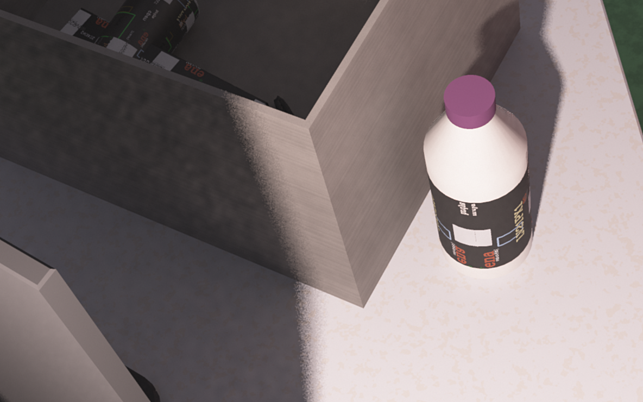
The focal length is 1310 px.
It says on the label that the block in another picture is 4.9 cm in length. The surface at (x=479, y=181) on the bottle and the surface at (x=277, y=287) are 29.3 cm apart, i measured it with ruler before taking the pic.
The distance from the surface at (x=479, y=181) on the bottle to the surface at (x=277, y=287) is 29.3 cm.
